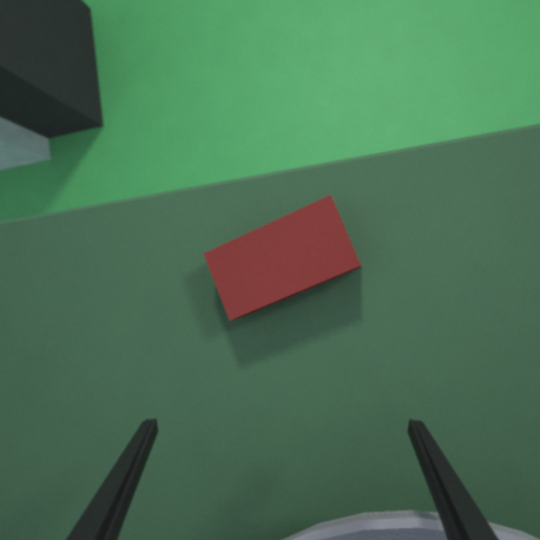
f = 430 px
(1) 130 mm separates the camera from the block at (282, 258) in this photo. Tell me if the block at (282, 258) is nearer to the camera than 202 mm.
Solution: yep
